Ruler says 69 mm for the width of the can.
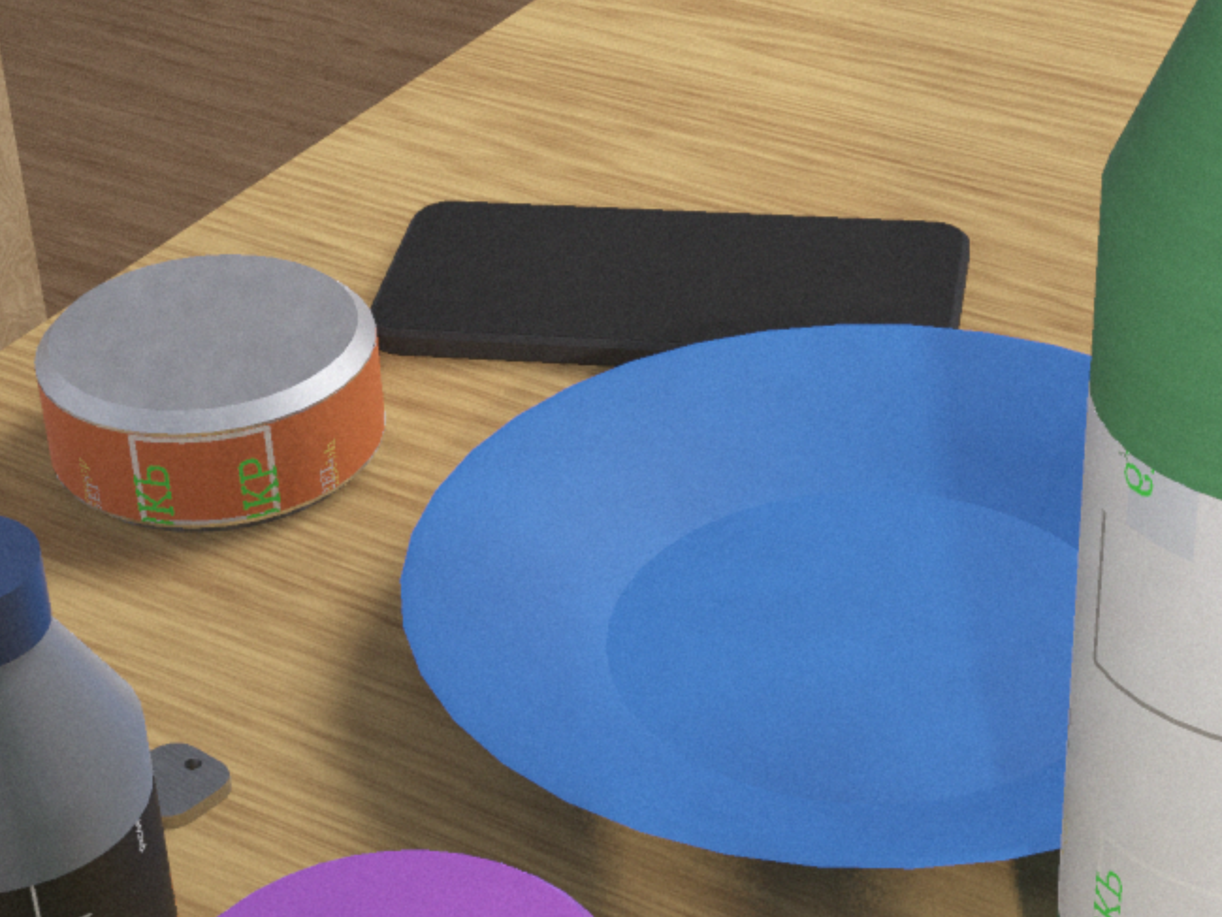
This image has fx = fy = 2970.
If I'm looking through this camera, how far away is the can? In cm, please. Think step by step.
Physical size ≈ 6.9 cm (your figure)
Edge pixels: (43, 421), (379, 365)
Size in pixels = sqrt((379 - 43)^2 + (421 - 365)^2) = 341 px
Depth = focal length * physical size / size in pixels = 2970 * 6.9 / 341 = 60.1 cm
